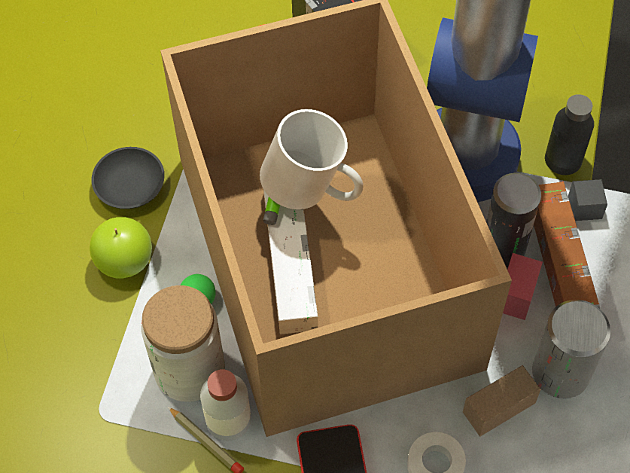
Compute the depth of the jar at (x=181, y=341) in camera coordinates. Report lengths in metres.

1.28 metres

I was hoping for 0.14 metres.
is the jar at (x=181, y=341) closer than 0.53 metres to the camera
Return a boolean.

False

